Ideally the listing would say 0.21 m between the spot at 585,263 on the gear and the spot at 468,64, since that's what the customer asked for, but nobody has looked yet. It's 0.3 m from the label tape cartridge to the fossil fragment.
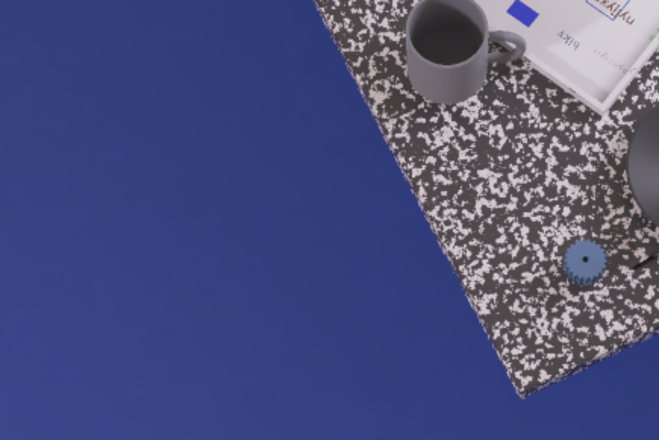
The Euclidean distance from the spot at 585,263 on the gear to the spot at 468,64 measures 0.22 m.
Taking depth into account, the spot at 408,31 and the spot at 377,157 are 1.03 m apart.
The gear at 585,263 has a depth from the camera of 2.75 m.
